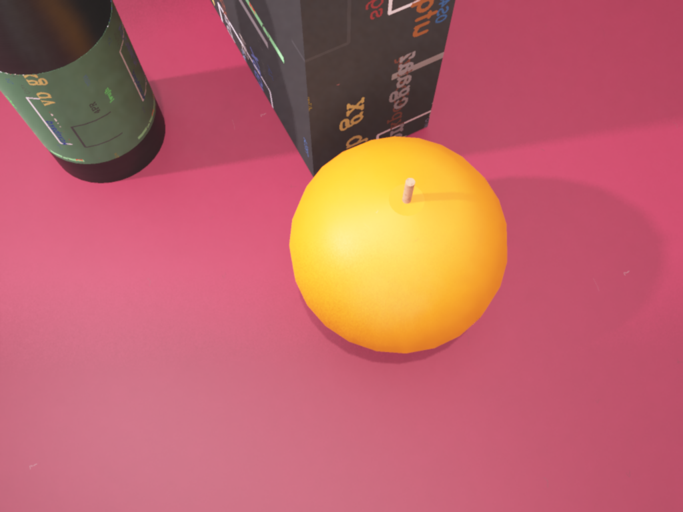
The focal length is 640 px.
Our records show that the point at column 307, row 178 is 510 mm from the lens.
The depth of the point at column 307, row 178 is 510 mm.
